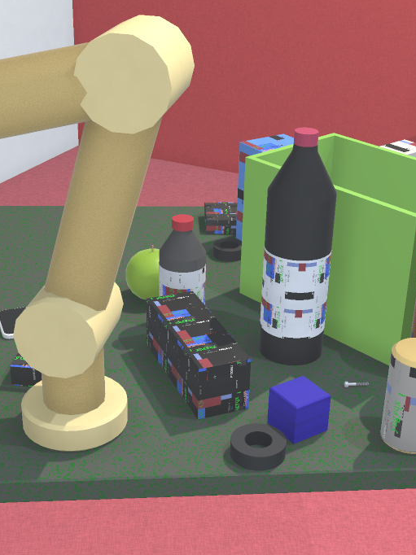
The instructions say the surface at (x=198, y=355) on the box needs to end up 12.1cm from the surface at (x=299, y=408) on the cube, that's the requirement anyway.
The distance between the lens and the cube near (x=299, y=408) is 100.3cm.
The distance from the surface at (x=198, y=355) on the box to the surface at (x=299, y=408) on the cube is 14.1cm.
